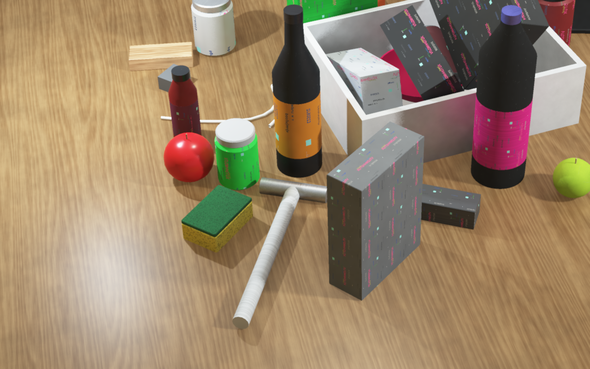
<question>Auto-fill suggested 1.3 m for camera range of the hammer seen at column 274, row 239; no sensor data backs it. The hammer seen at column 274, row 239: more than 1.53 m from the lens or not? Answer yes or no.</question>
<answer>yes</answer>
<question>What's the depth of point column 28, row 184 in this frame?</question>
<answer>2.11 m, roughly.</answer>
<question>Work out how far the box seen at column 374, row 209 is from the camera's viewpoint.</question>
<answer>About 1.8 m from the camera.</answer>
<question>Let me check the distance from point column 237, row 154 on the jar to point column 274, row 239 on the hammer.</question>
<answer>It's about 0.16 m.</answer>
